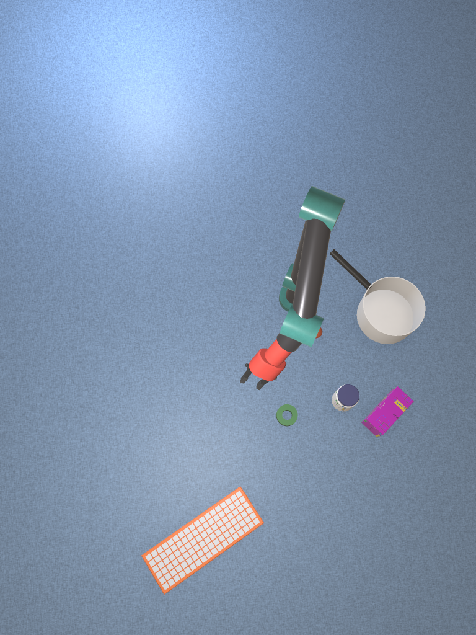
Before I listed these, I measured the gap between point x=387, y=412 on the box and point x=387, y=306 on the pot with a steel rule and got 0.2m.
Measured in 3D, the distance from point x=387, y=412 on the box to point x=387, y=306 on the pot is 0.2m.
